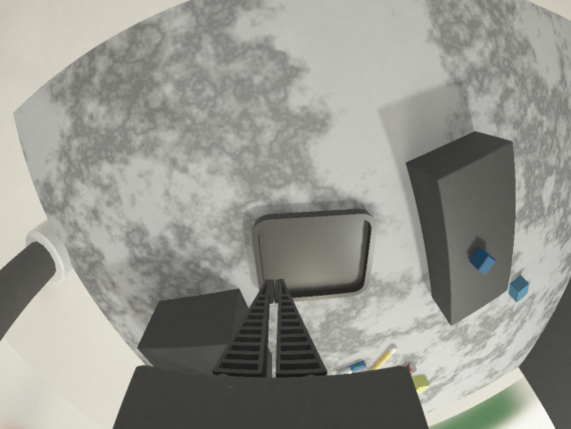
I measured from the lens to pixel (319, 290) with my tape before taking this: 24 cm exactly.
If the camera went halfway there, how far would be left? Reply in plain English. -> That comes to 12 cm.
